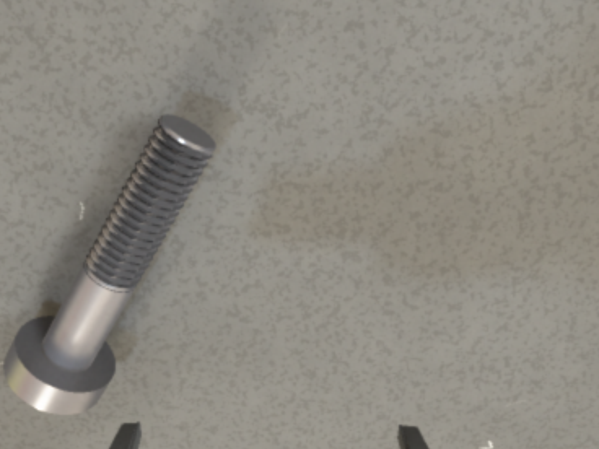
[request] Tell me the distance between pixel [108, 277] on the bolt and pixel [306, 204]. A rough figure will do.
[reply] About 7 cm
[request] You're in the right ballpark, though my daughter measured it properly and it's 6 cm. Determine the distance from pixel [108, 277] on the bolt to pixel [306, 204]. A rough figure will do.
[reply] 6 cm
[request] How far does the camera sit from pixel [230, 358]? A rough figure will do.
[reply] About 20 cm
